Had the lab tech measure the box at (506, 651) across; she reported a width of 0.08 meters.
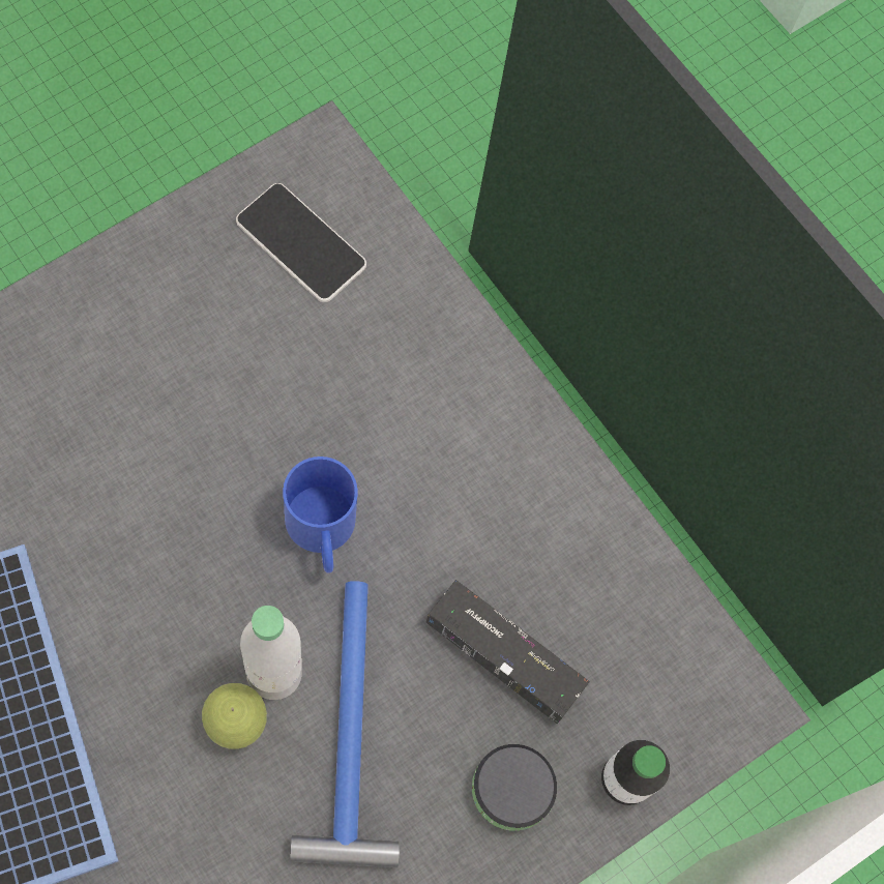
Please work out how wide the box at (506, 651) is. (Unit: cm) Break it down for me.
Real span ≈ 8.0 cm (your figure)
Answer: 8.0 cm
